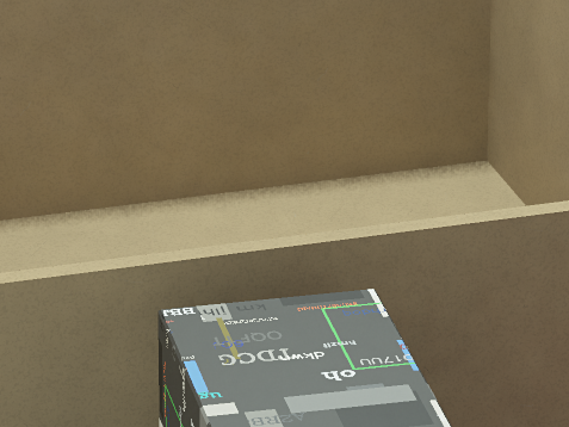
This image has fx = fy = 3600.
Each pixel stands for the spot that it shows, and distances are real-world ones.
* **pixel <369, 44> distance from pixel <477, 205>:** 3.2 inches
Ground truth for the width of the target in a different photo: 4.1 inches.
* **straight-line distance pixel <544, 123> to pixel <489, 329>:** 14.4 inches
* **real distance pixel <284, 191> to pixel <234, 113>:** 1.7 inches
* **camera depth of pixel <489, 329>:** 44.8 inches
